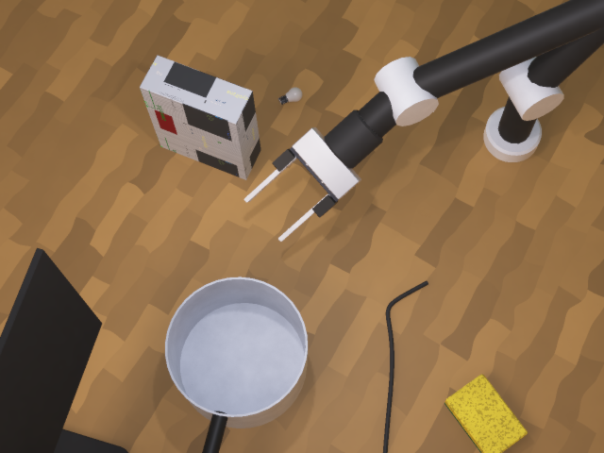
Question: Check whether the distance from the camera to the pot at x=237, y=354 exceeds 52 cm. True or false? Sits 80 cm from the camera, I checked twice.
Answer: true

